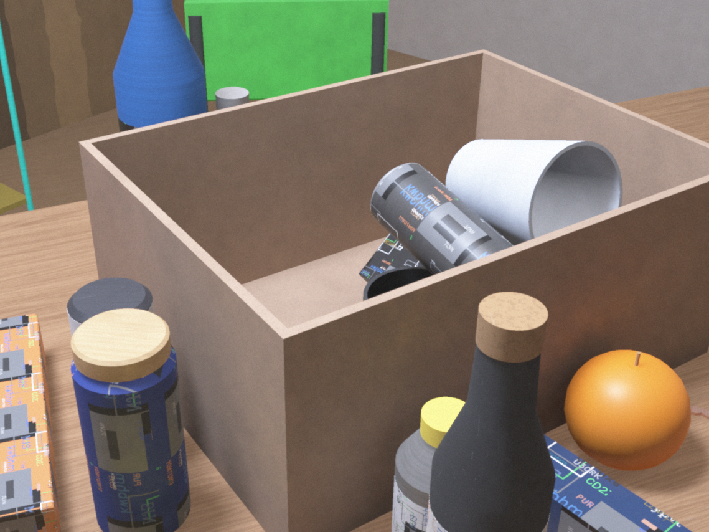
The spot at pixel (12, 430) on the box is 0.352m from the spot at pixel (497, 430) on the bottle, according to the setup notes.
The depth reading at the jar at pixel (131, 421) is 0.54m.
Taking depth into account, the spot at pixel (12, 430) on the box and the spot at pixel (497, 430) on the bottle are 0.352m apart.
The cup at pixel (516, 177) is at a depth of 0.657m.
